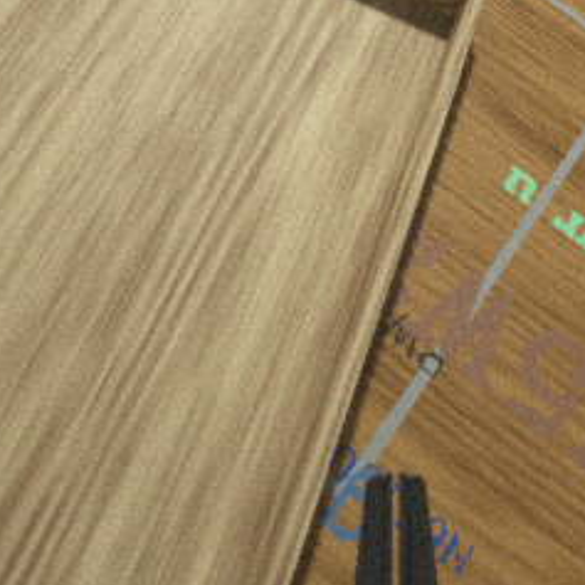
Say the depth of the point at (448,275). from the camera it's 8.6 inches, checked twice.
The depth is 8.6 inches.
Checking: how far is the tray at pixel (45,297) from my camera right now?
The depth is 7.7 inches.
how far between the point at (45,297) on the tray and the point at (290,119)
Straight line: 3.1 inches.
